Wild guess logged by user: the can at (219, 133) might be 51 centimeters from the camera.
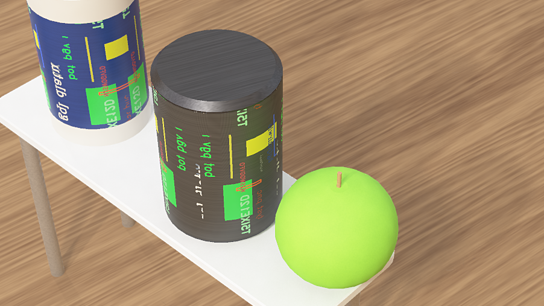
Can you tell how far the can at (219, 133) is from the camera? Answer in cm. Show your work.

True size ≈ 12.6 cm
Edges: (216, 29), (216, 242)
Apparent size = 242 − 29 = 213 px
Focal length ≈ 1040 px
Distance = focal length × true size / apparent size = 1040 × 12.6 / 213 = 61.5 cm
